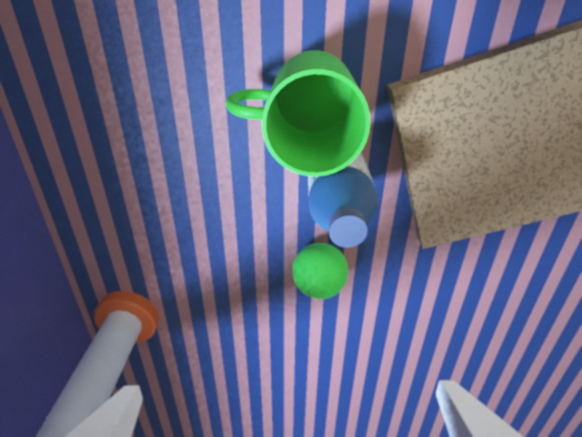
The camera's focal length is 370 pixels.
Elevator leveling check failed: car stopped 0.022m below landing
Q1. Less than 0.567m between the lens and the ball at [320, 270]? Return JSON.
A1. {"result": true}

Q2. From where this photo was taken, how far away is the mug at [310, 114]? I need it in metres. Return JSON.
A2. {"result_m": 0.388}

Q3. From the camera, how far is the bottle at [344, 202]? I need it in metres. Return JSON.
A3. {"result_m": 0.301}

